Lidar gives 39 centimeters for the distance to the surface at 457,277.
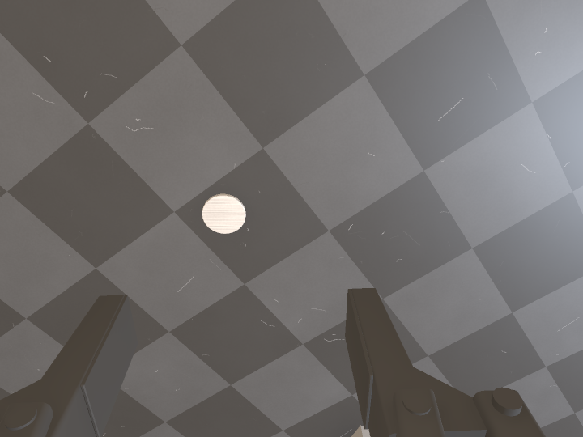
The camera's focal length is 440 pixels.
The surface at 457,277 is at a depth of 39 centimeters.
